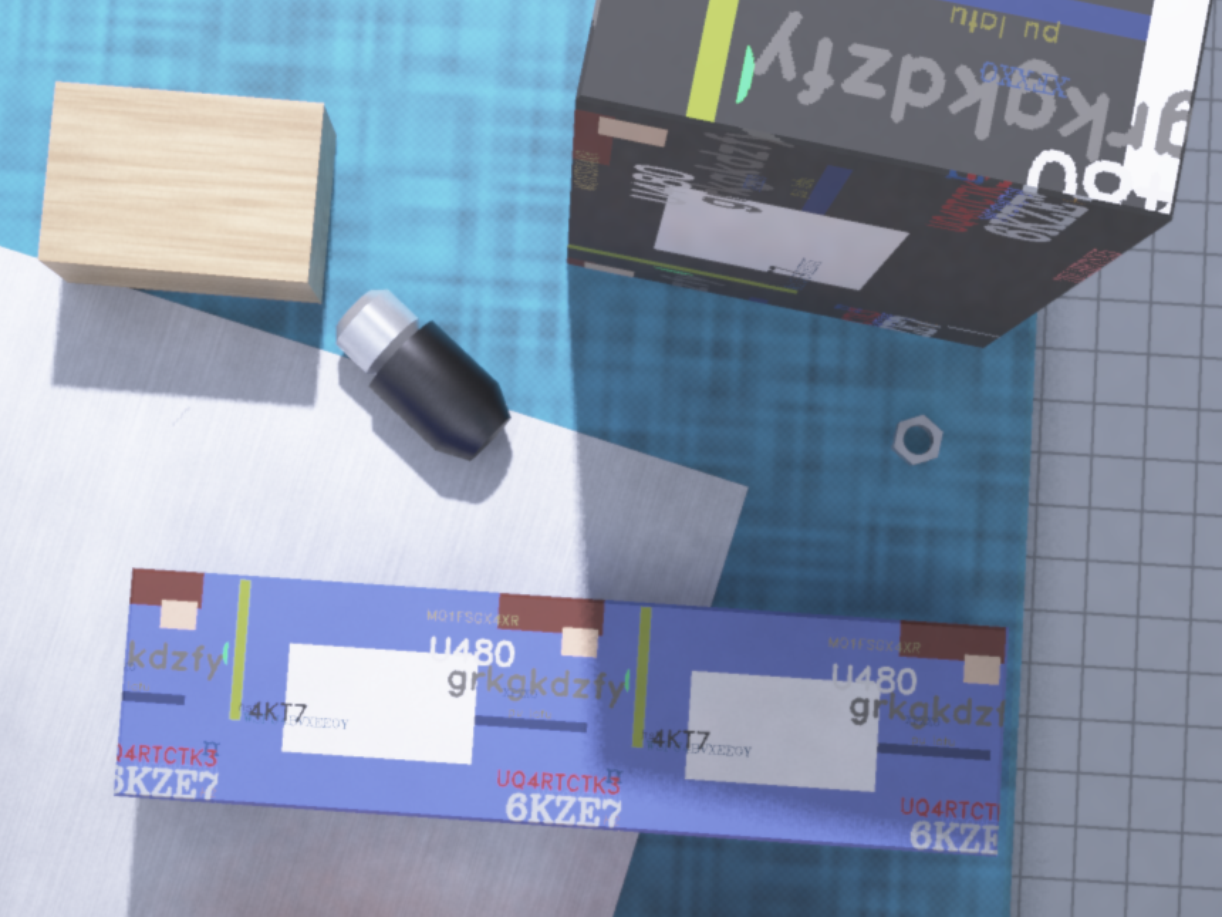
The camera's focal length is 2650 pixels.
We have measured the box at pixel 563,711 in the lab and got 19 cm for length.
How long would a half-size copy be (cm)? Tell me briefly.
Going by the figure you gave, it's 9.5 cm.

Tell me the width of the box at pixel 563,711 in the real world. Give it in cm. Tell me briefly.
The width across the box at pixel 563,711 works out to 4.9 cm.

